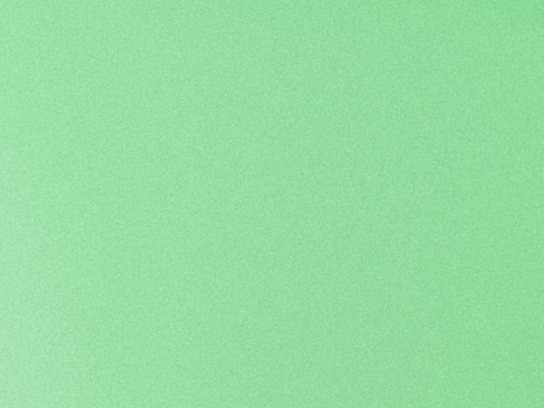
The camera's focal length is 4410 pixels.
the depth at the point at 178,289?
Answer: 90.2 cm.
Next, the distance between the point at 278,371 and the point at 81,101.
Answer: Somewhere around 9.5 cm.
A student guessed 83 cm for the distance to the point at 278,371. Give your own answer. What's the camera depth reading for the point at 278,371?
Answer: Somewhere near 88.3 cm.
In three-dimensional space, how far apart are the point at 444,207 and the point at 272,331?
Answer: 5.2 cm
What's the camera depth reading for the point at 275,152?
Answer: It's 93.5 cm away.
